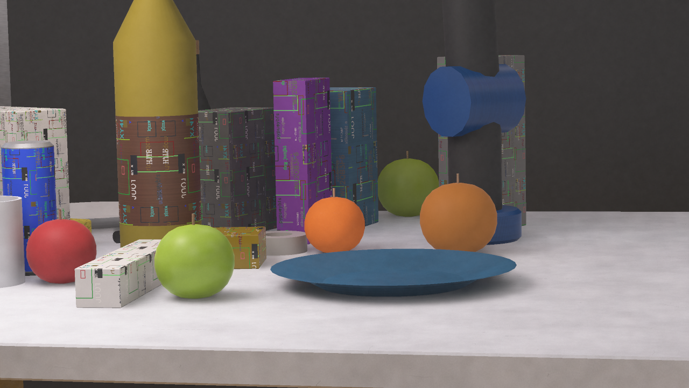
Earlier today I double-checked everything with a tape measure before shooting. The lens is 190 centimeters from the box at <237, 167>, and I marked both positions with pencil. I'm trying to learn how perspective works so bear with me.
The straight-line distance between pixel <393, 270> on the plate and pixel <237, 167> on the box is 37 centimeters.
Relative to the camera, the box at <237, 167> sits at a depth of 190 centimeters.
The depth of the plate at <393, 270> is 159 centimeters.
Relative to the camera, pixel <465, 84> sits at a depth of 177 centimeters.
